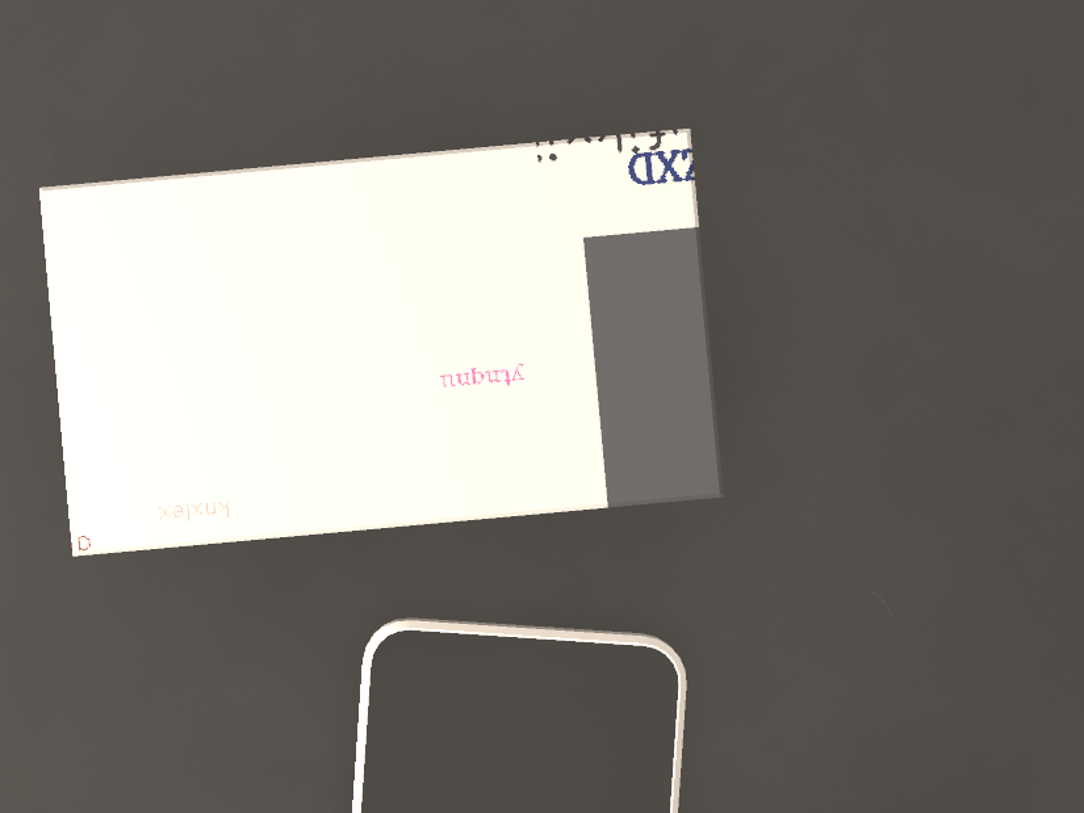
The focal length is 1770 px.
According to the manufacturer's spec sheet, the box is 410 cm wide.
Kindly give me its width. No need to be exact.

I think there's been a mix-up: it looks like 7 cm, not 410 cm.

